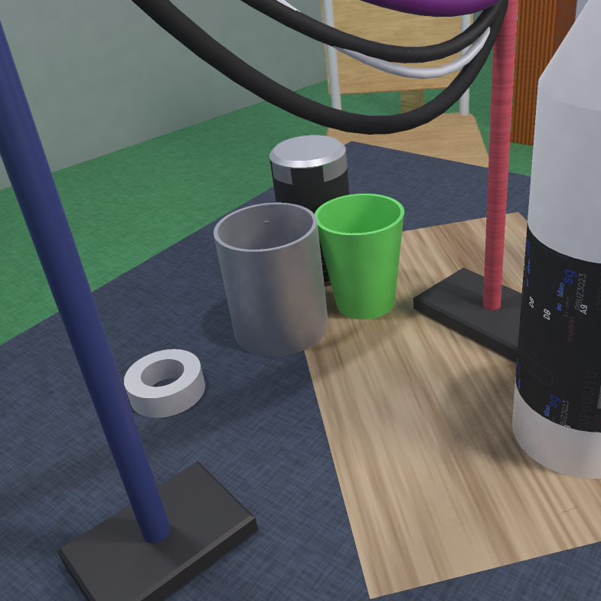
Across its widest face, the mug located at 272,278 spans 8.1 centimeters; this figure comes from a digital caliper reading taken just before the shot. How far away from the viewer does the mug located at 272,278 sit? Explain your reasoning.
True size: about 8.1 cm (given)
Endpoints: (224, 286), (322, 272)
Apparent size = sqrt((322 - 224)^2 + (286 - 272)^2) = 99 px
Focal length: about 690 px
Depth = focal length * true size / apparent size = 690 * 8.1 / 99 = 56.5 cm
